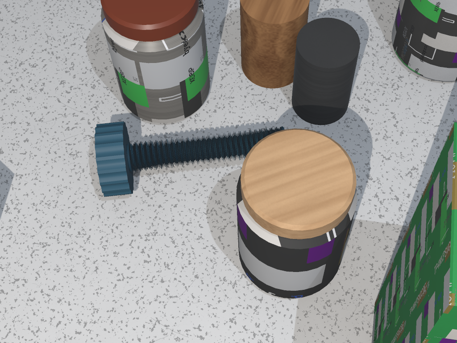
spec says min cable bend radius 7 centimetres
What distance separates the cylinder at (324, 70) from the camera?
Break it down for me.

True size ≈ 3.9 cm
Opposite edges: (294, 68), (354, 74)
Size in the image = √((354 − 294)² + (74 − 68)²) = 60 px
Focal length ≈ 760 px
Depth = focal length × true size / size in the image = 760 × 3.9 / 60 = 49.4 cm
